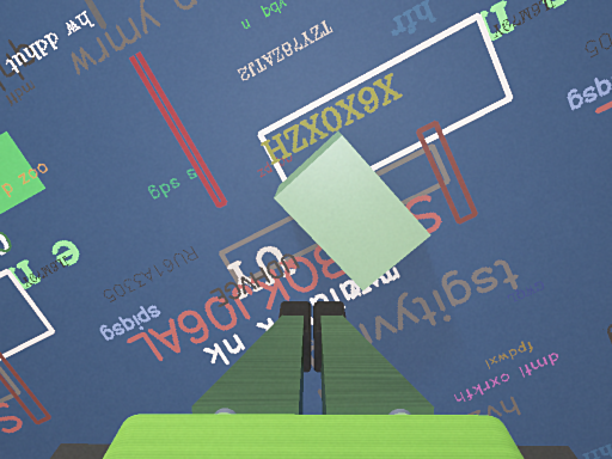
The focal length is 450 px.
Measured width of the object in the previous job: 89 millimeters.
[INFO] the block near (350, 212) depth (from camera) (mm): 252
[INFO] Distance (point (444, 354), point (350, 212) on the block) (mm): 140
